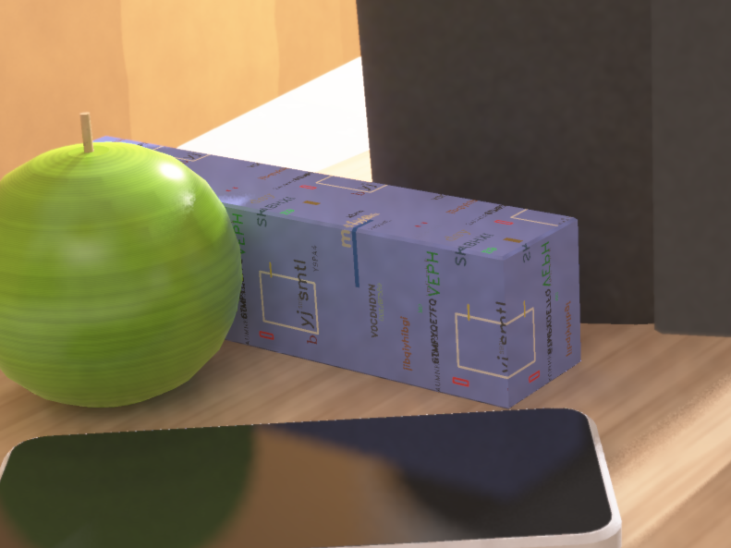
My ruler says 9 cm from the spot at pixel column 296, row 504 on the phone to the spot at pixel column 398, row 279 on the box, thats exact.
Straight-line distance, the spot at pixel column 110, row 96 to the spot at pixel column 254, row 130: 29 cm.
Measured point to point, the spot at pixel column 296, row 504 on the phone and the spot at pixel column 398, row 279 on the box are 9 cm apart.
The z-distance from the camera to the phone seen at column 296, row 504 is 45 cm.
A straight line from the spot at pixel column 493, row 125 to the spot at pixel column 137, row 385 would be 13 cm long.
